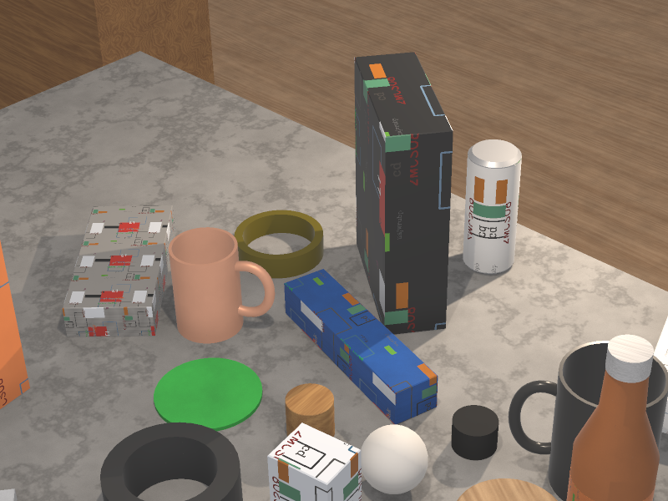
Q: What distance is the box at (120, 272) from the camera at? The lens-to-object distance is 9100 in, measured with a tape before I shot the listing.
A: 9100 in can't be right. It looks like about 49.9 in.
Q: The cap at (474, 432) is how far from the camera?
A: 42.4 in
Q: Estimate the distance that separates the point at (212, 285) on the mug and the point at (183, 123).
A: 17.8 in
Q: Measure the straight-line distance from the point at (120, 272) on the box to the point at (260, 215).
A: 7 in
